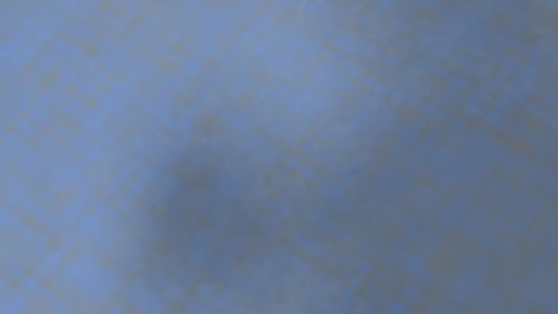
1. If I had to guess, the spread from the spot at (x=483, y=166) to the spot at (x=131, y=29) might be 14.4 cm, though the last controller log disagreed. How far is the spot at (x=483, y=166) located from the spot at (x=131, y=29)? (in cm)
10.7 cm.
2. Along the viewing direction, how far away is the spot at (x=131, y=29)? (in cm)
24.8 cm.
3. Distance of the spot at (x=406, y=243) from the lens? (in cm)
20.7 cm.
